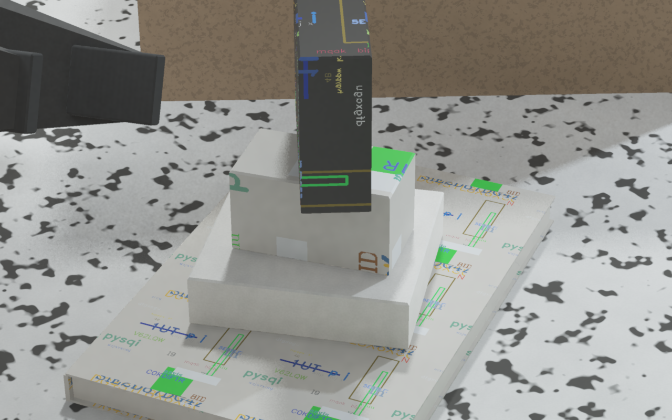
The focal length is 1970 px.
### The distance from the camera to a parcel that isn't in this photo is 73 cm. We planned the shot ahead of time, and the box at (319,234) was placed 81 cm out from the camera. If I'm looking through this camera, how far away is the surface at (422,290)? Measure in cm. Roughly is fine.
Approx. 83 cm.

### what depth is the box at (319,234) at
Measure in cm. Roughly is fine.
81 cm.

